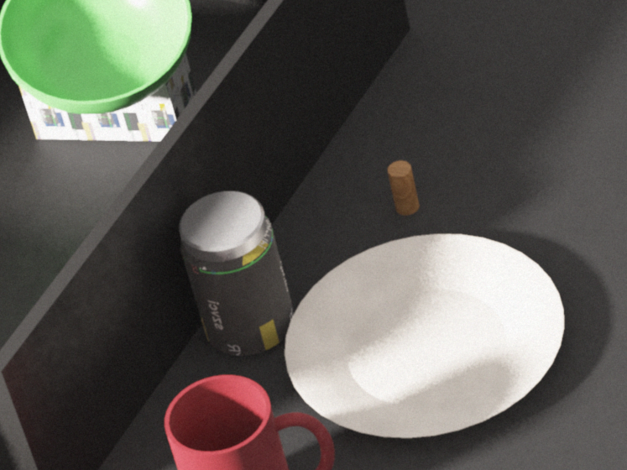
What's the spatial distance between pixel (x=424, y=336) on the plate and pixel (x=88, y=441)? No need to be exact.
~1ft
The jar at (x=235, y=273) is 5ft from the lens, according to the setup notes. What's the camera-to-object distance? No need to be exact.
5ft
